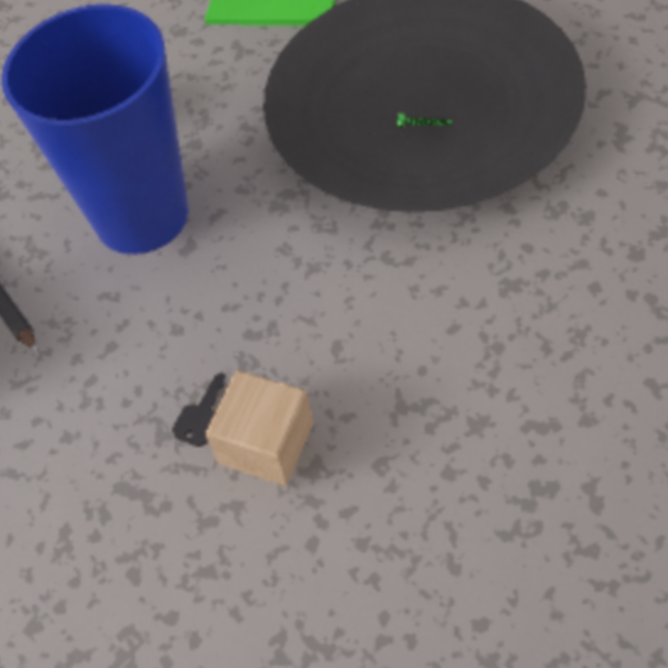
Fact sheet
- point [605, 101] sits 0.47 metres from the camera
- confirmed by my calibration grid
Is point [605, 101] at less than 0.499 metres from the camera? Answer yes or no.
Yes

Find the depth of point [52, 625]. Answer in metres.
0.346 metres

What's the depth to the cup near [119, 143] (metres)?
0.369 metres

